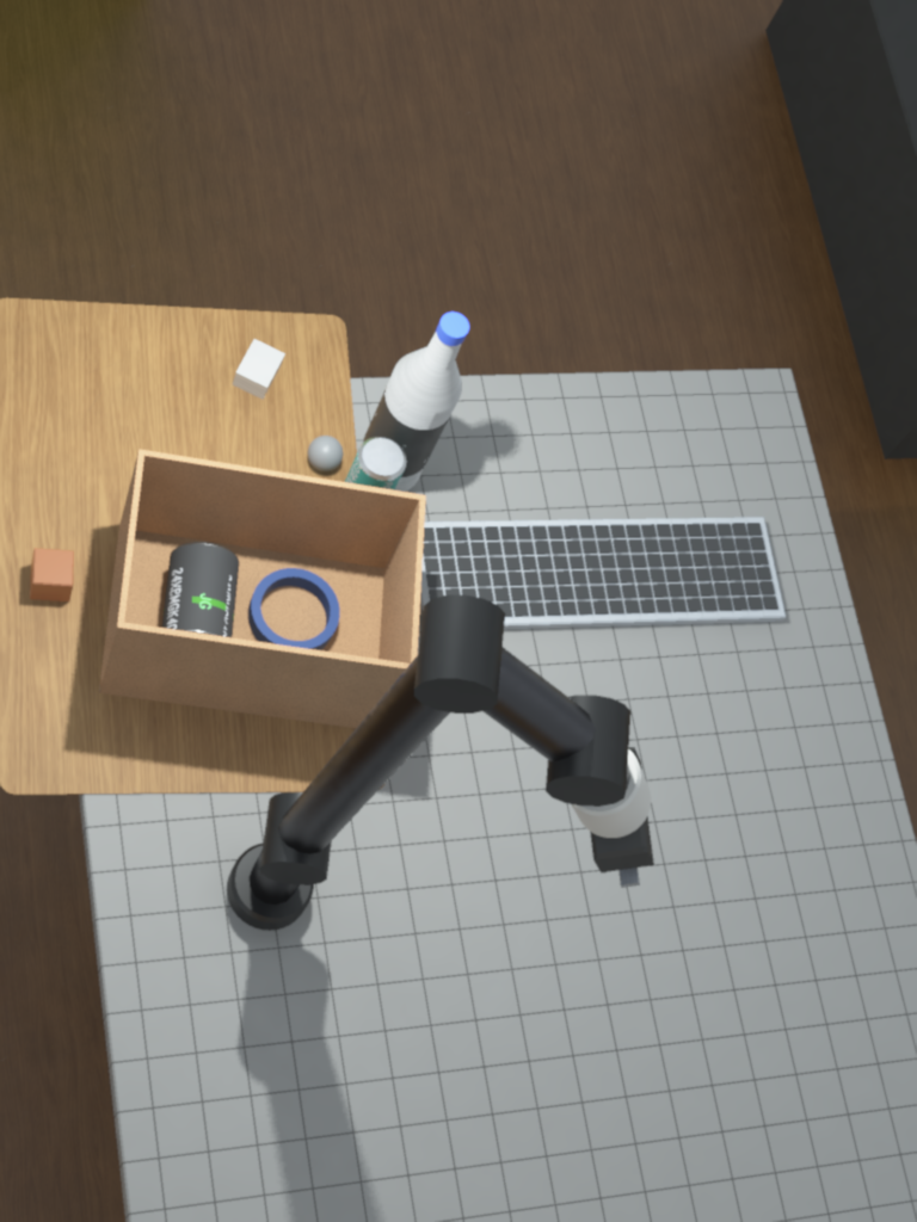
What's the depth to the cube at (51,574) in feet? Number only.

7.3

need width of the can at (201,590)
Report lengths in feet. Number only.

0.2

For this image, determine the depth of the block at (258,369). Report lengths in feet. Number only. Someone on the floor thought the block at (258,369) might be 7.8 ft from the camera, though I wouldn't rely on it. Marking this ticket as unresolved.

7.9

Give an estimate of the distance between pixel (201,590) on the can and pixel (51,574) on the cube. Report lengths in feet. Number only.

0.5

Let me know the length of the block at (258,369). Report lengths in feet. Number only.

0.2

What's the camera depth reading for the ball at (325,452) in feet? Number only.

7.8

